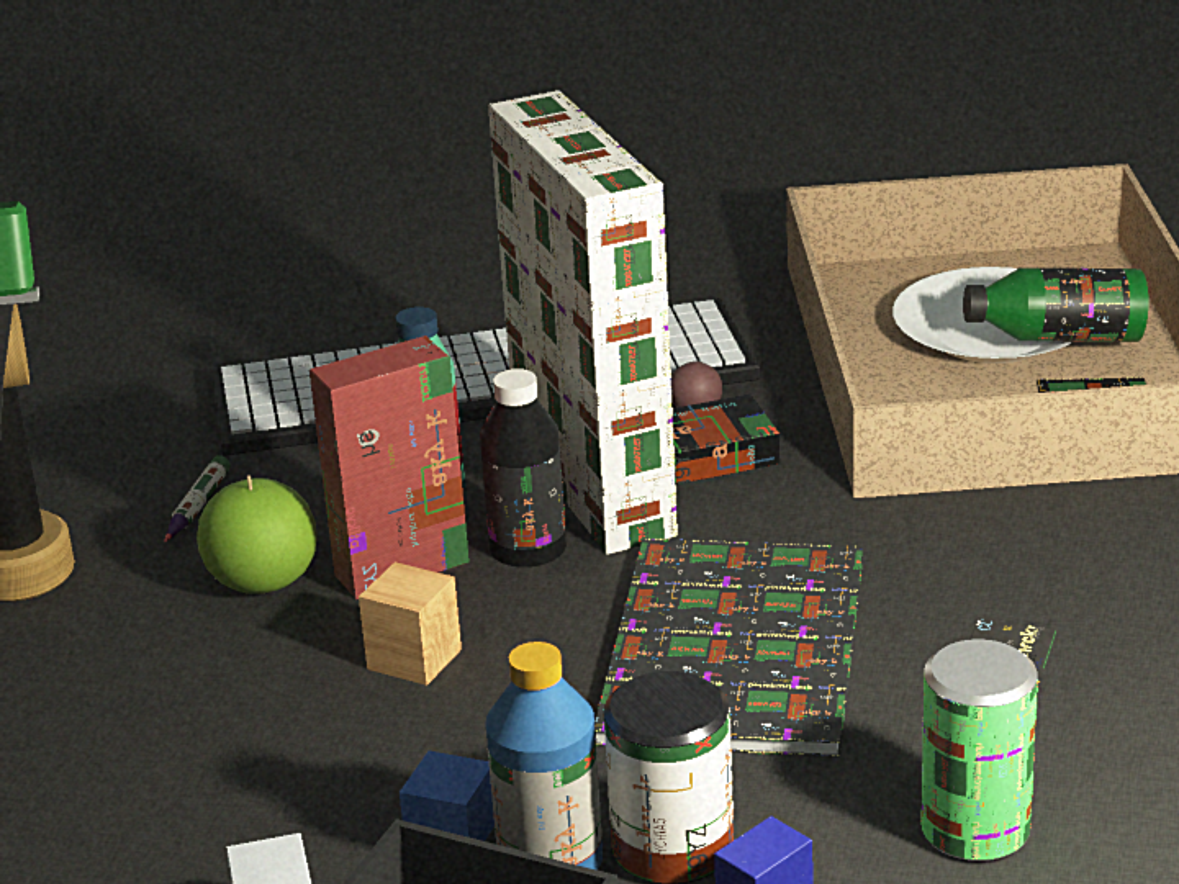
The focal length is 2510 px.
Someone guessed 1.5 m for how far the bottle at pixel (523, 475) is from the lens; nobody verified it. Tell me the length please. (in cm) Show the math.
Depth ≈ 178.6 cm
Edge pixels: (513, 371), (530, 565)
Size in pixels = √((530 − 513)² + (565 − 371)²) = 195 px
True size = depth × size in pixels ÷ focal length = 178.6 × 195 ÷ 2510 = 13.9 cm
